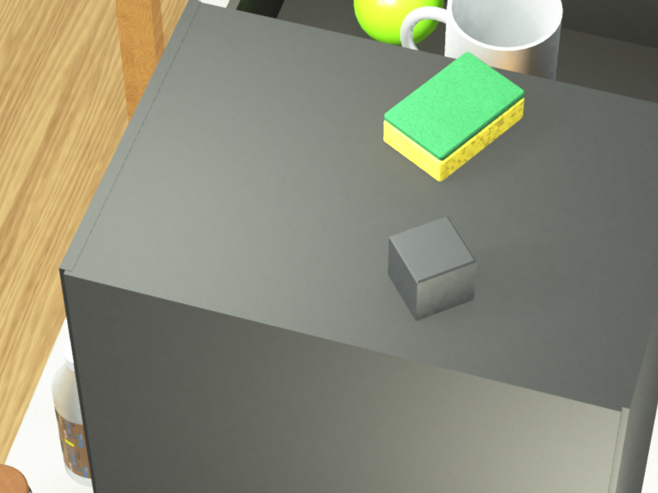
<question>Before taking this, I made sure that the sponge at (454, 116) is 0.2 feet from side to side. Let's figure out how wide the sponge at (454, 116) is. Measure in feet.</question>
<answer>0.2 feet</answer>
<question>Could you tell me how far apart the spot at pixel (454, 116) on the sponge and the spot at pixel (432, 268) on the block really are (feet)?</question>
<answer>0.5 feet</answer>
